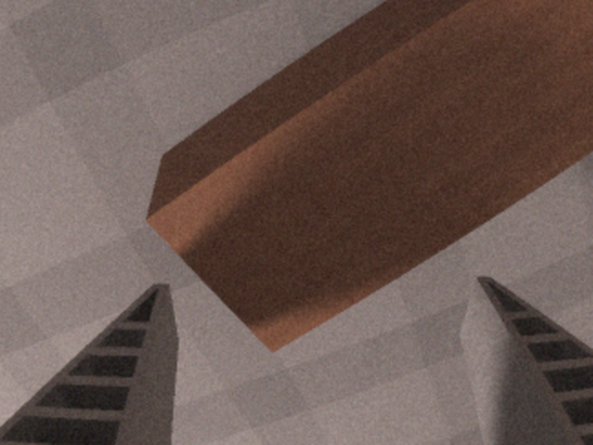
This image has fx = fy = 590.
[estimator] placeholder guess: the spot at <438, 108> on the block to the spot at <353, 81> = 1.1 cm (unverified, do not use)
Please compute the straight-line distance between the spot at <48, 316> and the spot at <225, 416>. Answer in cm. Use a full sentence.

A string stretched from the spot at <48, 316> to the spot at <225, 416> would measure 5.7 cm.

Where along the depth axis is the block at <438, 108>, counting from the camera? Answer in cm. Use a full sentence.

In camera coordinates, the block at <438, 108> has a depth of 9.3 cm.

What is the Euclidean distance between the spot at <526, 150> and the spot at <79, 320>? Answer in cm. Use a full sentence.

The direct distance between the spot at <526, 150> and the spot at <79, 320> works out to 11 cm.

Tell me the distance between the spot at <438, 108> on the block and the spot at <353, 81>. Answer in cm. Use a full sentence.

The spot at <438, 108> on the block and the spot at <353, 81> are 1.5 cm apart.

